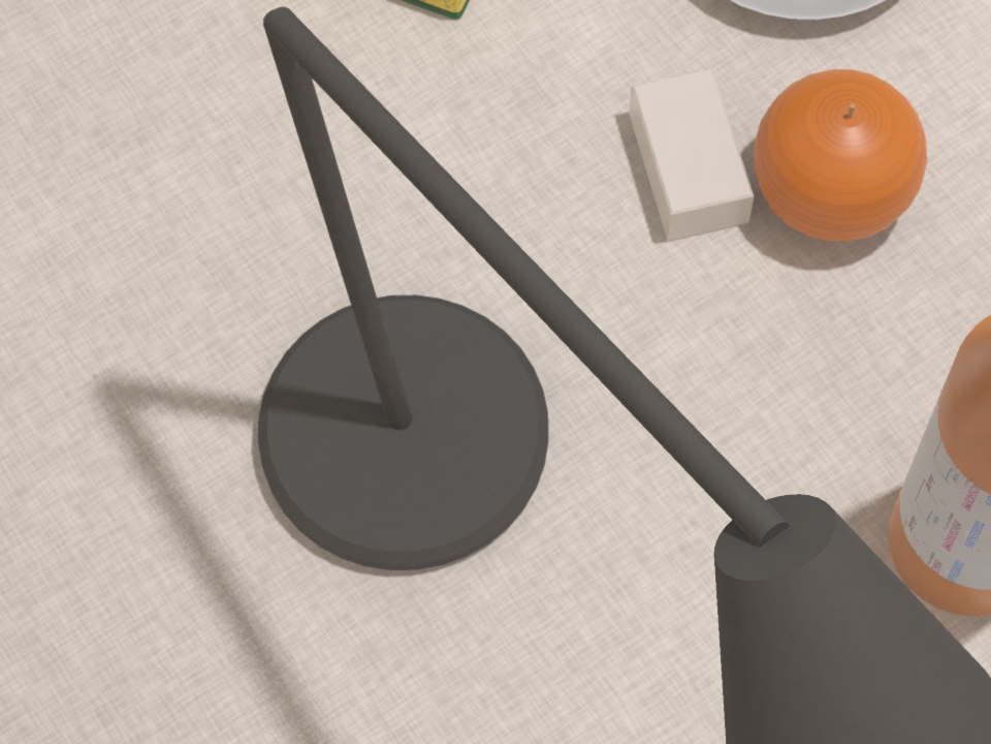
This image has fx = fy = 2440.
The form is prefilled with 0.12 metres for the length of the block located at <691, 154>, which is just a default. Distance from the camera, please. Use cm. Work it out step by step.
Actual span ≈ 8.0 cm
Edge pixels: (667, 77), (714, 230)
Span in the image = √((714 − 667)² + (230 − 77)²) = 160 px
Depth = focal length × actual span / span in the image = 2440 × 8.0 / 160 = 122.0 cm
